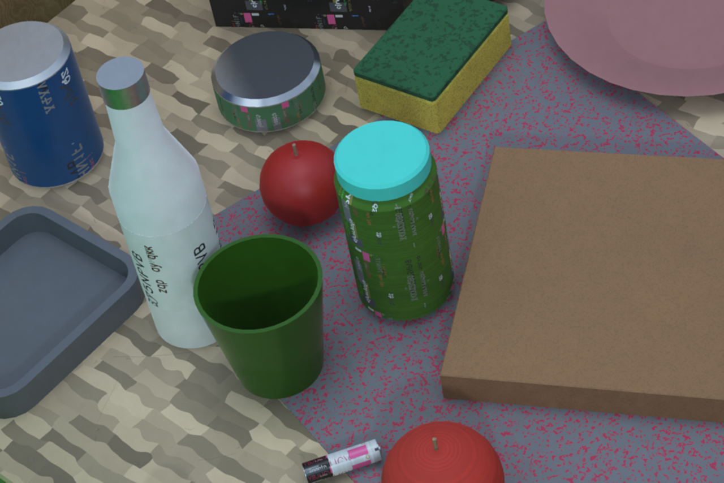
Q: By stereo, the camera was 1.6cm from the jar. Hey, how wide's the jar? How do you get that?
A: 1.6cm can't be right, so I'll go by the picture.
Depth ≈ 123.8 cm
Edge pixels: (344, 231), (443, 209)
Span in the image = √((443 - 344)² + (231 - 209)²) = 101 px
Focal length ≈ 1880 px
Physical span = depth · span in the image / focal length = 123.8 · 101 / 1880 = 6.7 cm
